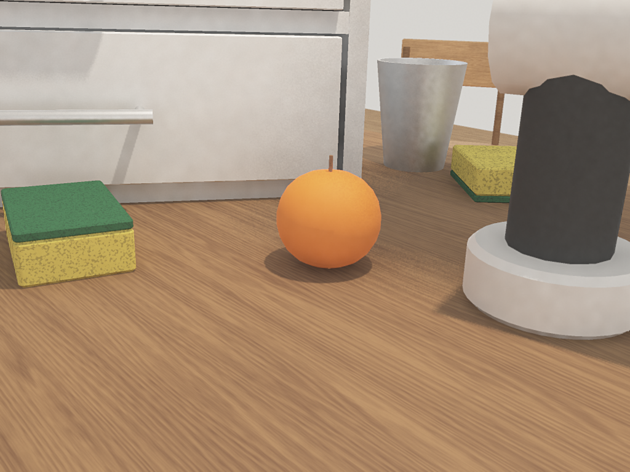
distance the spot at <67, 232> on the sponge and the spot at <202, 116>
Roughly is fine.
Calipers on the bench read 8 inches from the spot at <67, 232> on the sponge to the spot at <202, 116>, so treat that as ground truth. As the crow flies, the spot at <67, 232> on the sponge to the spot at <202, 116> is 8 inches.
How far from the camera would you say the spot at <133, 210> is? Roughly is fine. In camera coordinates, the spot at <133, 210> has a depth of 23 inches.
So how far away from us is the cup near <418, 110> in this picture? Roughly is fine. The scene depth at the cup near <418, 110> is 29 inches.
